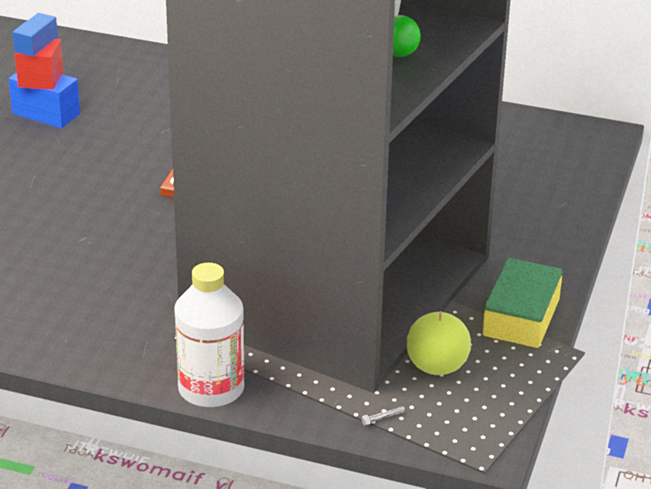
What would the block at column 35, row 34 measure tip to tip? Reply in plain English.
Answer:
Approximately 0.06m.
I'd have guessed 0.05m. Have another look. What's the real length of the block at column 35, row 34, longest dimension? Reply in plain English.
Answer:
I'd put the block at column 35, row 34 at 0.06m.
